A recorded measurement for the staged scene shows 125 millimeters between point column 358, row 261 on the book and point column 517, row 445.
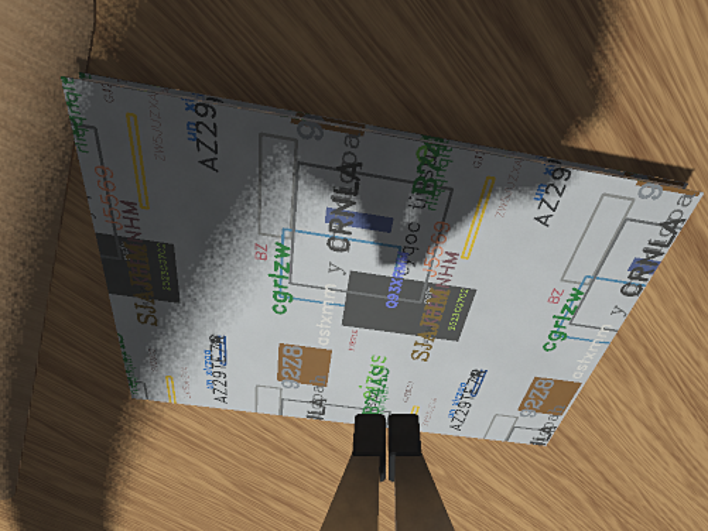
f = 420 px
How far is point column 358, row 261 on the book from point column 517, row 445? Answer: 125 millimeters.
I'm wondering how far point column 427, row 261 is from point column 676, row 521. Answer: Around 225 millimeters.
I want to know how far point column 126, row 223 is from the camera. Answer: Around 129 millimeters.
